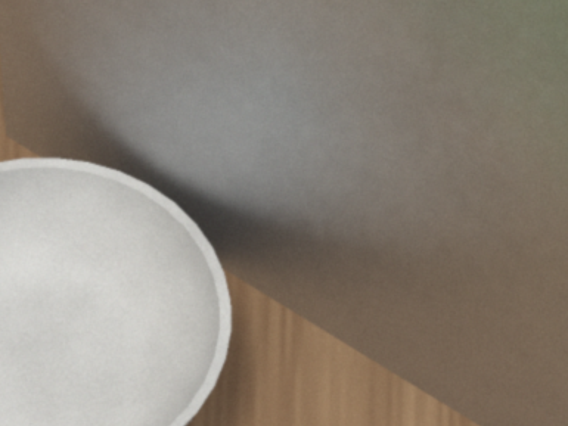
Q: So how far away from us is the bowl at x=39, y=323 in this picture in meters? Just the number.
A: 1.71
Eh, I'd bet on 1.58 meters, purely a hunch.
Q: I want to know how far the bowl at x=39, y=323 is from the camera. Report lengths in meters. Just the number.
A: 1.71
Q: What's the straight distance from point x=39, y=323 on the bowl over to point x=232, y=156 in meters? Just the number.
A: 0.08
